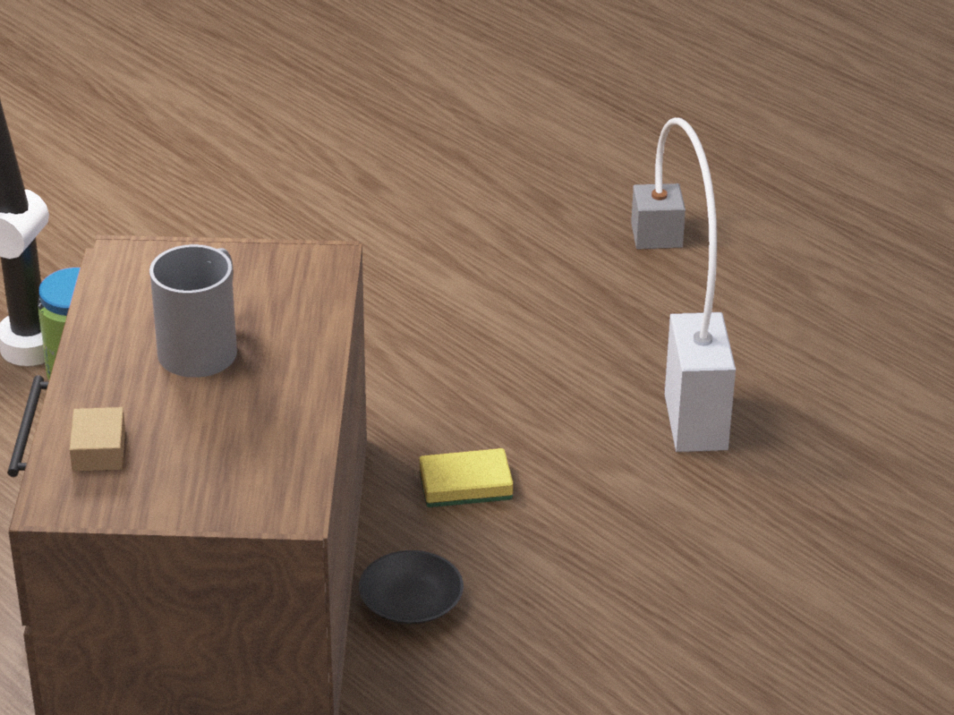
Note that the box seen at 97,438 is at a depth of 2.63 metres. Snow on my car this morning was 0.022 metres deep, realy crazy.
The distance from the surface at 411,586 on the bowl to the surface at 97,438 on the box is 0.49 metres.
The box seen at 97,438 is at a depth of 2.63 metres.
